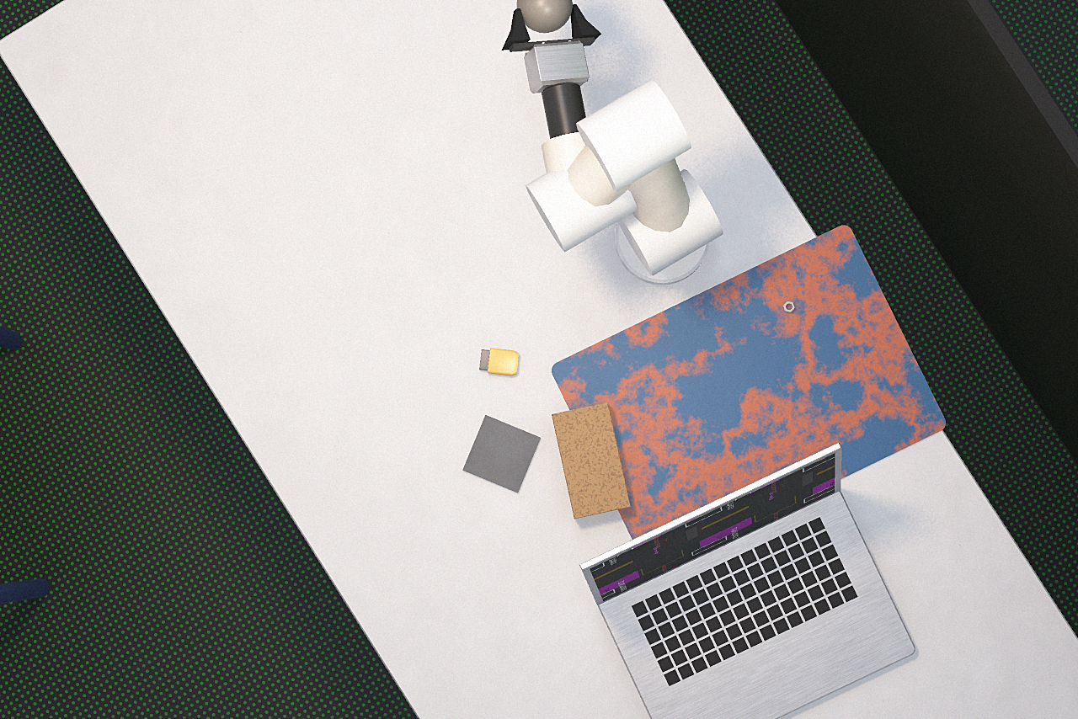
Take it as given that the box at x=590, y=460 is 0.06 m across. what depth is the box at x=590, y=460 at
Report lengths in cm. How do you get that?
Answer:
Real size = 6.0 cm (as stated)
Opposite edges: (562, 466), (618, 454)
Apparent size = √((618 − 562)² + (466 − 454)²) = 57 px
Focal length ≈ 2470 px
Distance from the camera = focal length × real size / apparent size = 2470 × 6.0 / 57 = 260.0 cm
